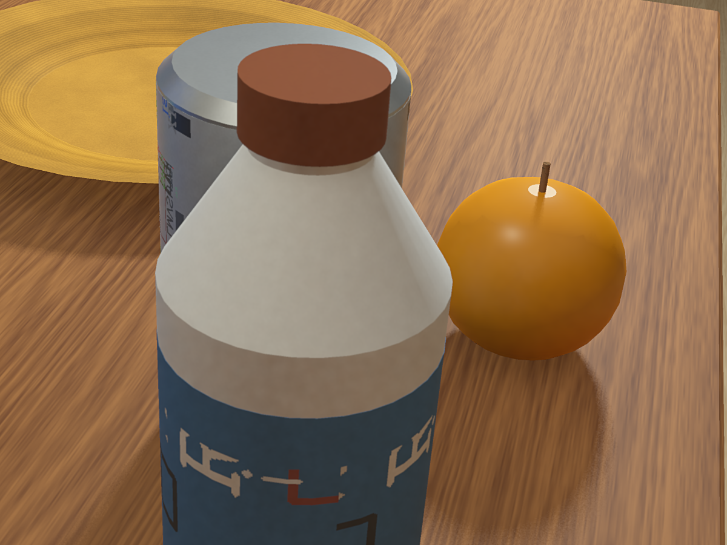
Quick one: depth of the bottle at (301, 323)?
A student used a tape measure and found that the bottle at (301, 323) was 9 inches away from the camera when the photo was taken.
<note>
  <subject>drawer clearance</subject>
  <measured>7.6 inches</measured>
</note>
9 inches
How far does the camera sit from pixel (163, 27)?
24.9 inches
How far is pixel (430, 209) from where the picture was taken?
19.7 inches
